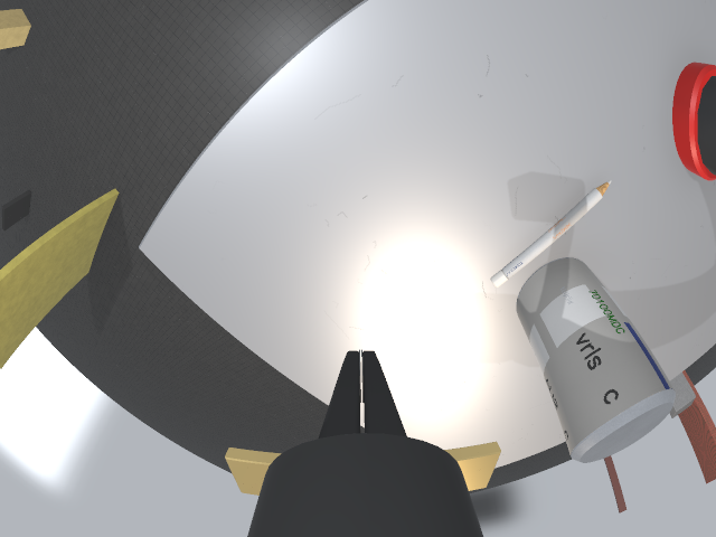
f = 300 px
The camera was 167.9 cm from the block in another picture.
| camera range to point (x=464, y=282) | 19.2 cm. |
